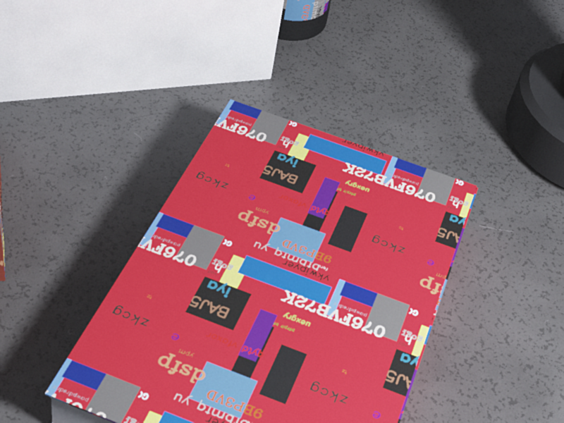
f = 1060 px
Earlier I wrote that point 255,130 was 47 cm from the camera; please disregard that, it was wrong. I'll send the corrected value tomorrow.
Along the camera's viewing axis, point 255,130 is 53.1 cm out.
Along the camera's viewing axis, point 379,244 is 49.1 cm out.
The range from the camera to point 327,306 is 46.2 cm.
